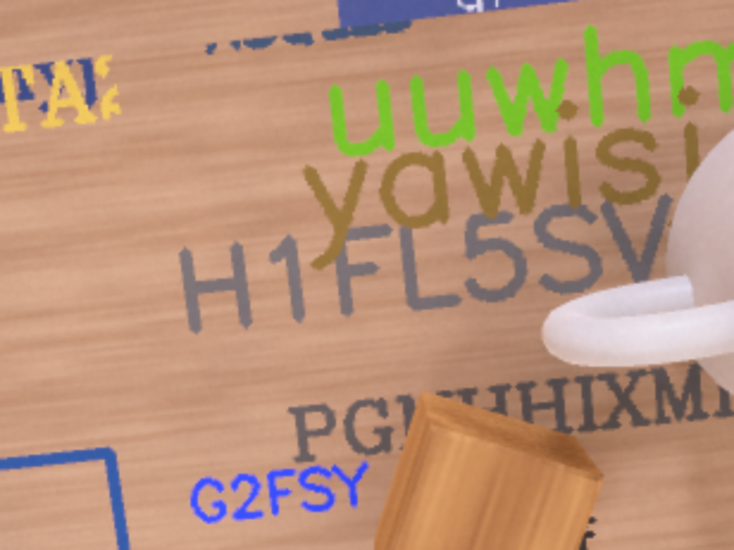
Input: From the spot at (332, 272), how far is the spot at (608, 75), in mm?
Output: They're about 81 mm apart.
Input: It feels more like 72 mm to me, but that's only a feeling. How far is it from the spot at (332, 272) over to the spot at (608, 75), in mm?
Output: It comes to 81 mm.
